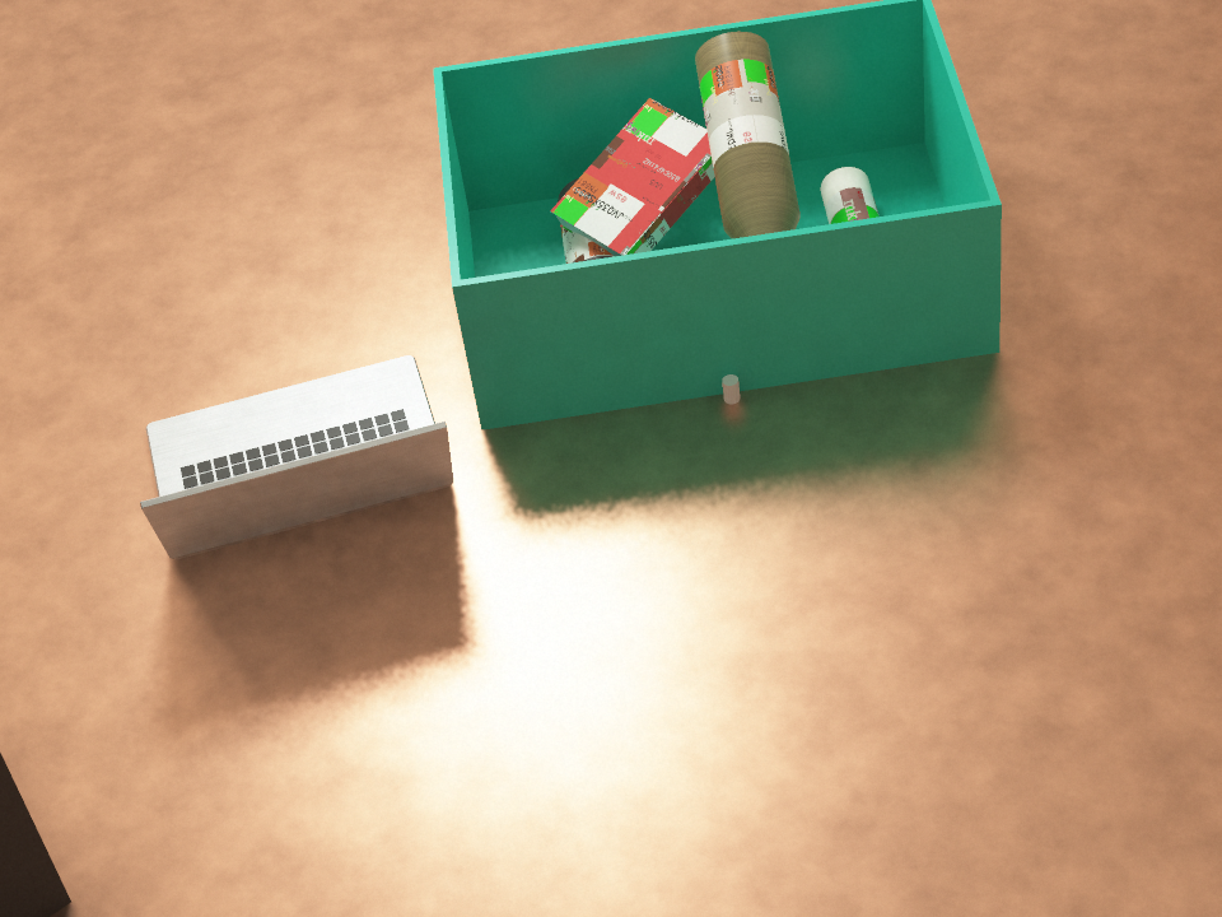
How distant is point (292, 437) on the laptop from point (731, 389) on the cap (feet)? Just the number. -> 1.7
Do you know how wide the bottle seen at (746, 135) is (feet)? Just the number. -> 0.3
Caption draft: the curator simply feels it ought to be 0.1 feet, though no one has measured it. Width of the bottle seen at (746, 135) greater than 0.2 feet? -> yes
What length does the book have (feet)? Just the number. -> 0.6
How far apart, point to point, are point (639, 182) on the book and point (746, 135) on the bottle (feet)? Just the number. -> 0.6
